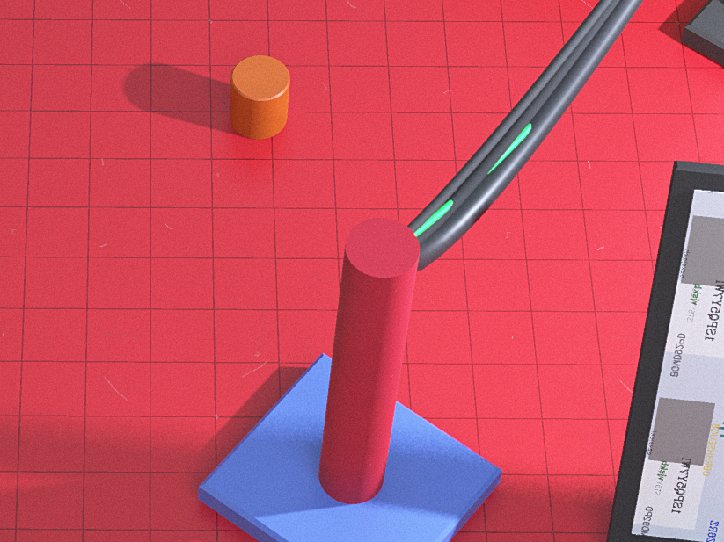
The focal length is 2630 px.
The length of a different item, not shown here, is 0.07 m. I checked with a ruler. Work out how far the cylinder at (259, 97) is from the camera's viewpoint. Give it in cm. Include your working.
True size ≈ 4.1 cm
Edges: (257, 138), (261, 56)
Size in the image = √((261 − 257)² + (138 − 56)²) = 82 px
Depth = focal length × true size / size in the image = 2630 × 4.1 / 82 = 131.5 cm
